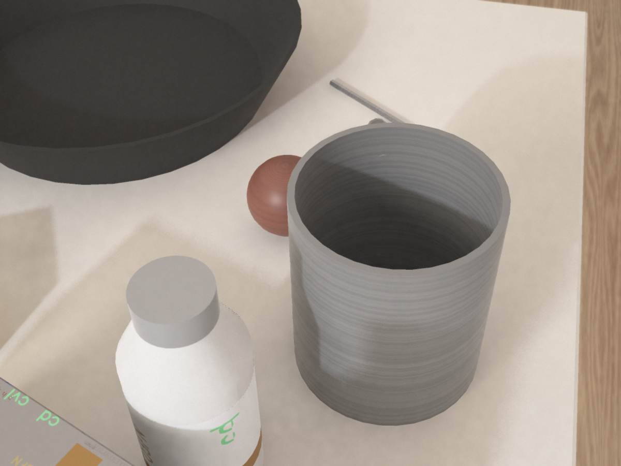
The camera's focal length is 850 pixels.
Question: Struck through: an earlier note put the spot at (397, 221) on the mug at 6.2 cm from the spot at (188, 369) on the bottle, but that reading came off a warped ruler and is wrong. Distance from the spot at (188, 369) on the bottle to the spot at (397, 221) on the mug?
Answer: About 14.9 cm.

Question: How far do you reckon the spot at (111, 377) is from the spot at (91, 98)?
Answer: I'd say 21.3 cm.

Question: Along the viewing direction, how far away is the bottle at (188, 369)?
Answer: It's about 28.5 cm away.

